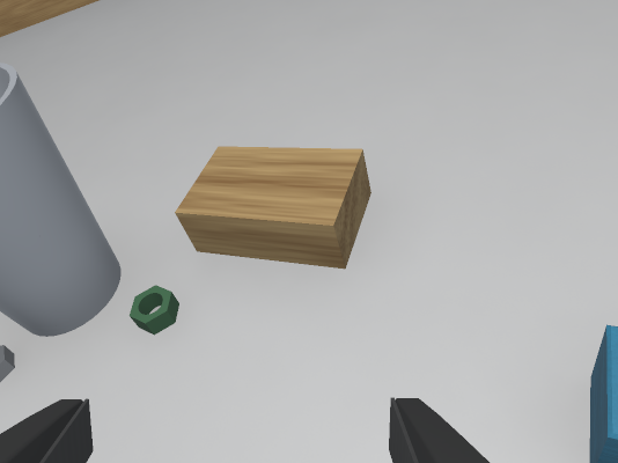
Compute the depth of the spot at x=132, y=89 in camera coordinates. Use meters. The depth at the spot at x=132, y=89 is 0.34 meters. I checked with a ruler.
0.34 meters

